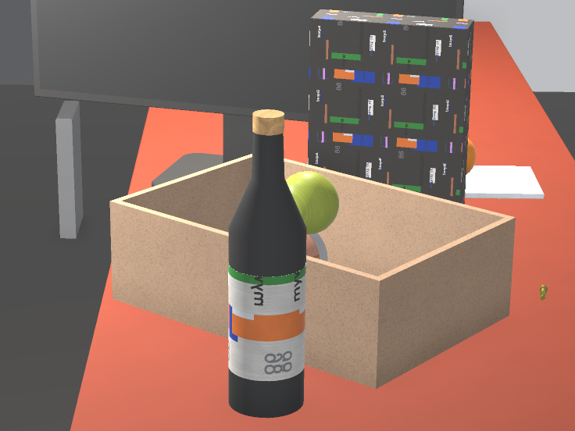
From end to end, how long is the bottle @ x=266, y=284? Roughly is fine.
0.3 metres
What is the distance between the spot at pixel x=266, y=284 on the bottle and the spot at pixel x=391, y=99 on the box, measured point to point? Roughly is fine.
0.5 metres
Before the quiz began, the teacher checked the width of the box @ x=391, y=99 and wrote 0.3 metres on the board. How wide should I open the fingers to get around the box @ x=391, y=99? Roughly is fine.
0.3 metres
